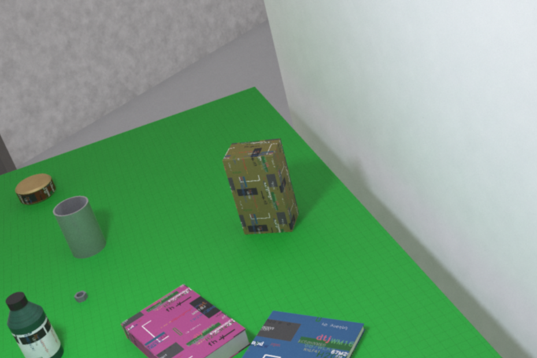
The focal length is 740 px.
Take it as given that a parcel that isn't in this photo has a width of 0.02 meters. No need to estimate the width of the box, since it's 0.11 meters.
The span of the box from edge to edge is 0.11 meters.
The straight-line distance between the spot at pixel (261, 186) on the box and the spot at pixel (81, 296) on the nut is 0.39 meters.
